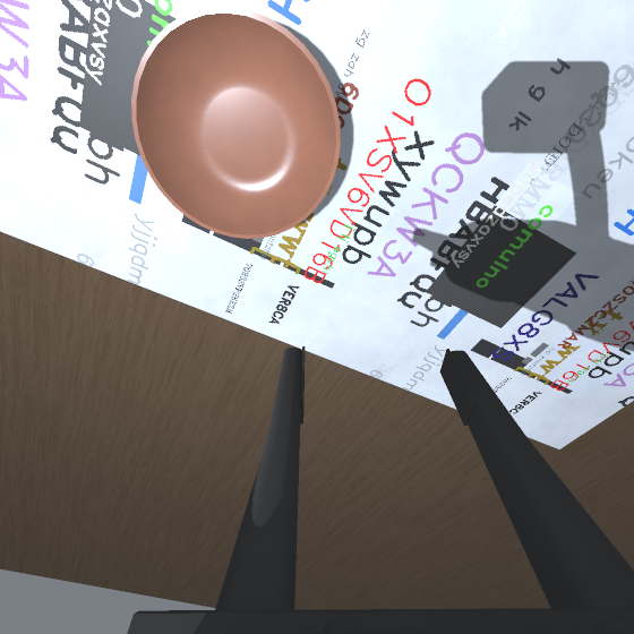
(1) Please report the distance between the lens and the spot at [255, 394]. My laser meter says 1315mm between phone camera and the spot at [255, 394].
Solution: 1315mm from the camera.
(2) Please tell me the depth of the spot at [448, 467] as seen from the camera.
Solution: The depth is 1558mm.
